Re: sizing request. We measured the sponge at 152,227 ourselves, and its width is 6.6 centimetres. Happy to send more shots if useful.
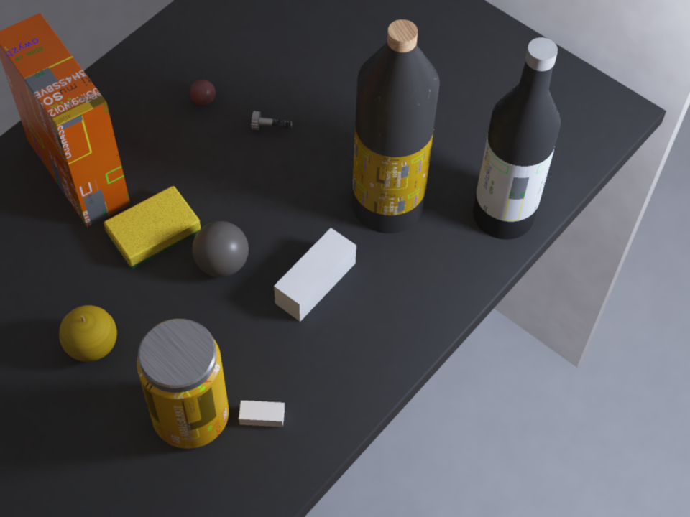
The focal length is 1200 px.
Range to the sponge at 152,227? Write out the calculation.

Real span = 6.6 cm (your figure)
Edge pixels: (140, 203), (166, 251)
Apparent span = √((166 - 140)² + (251 - 203)²) = 55 px
Depth = focal length · real span / apparent span = 1200 · 6.6 / 55 = 144.0 cm
